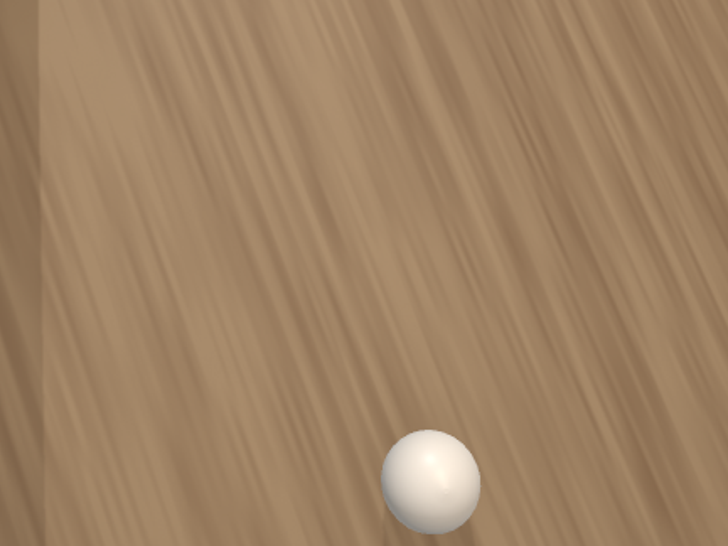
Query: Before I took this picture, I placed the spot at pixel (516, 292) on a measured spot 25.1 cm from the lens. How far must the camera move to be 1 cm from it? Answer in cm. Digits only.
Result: 24.1
